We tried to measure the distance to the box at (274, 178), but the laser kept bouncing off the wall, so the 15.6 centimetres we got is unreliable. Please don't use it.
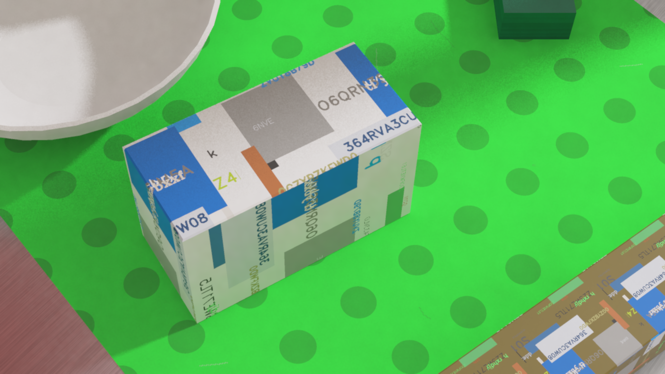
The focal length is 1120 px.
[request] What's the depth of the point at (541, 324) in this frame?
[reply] 51.1 centimetres
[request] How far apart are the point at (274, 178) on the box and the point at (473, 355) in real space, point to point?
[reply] 12 centimetres
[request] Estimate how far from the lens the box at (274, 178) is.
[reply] 50.5 centimetres
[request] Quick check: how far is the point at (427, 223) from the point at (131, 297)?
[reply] 15.7 centimetres
